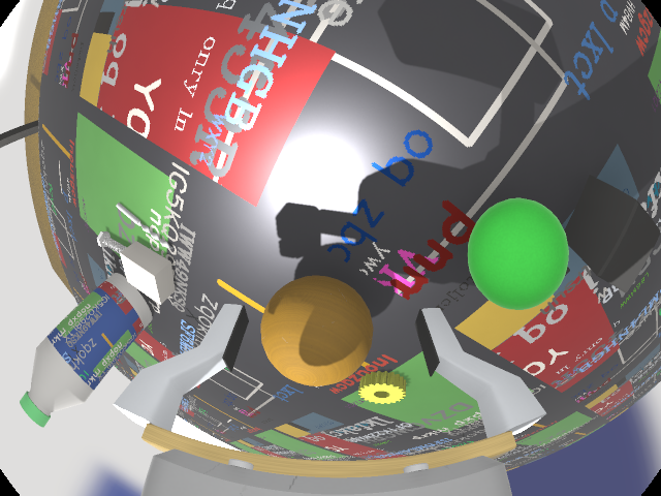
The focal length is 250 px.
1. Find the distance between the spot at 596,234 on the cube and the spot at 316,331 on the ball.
117 millimeters
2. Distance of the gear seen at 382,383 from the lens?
142 millimeters
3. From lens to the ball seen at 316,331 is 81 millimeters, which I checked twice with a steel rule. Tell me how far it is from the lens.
81 millimeters
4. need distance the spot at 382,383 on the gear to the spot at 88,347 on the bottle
230 millimeters
